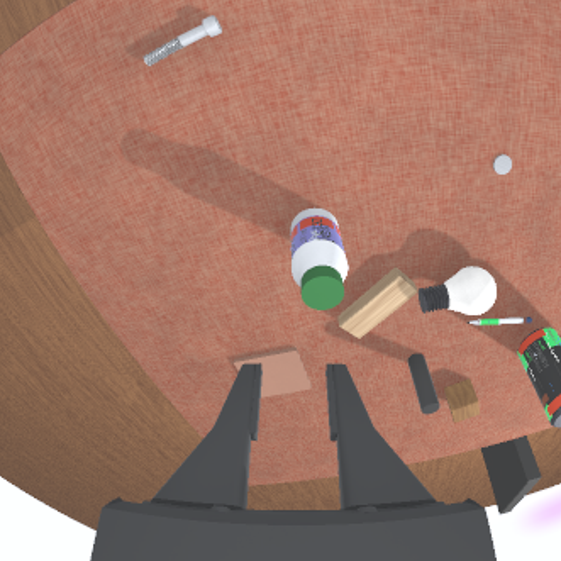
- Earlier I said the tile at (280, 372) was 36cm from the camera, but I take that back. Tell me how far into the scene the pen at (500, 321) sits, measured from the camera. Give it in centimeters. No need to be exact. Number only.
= 38
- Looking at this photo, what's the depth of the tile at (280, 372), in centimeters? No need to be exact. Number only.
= 43
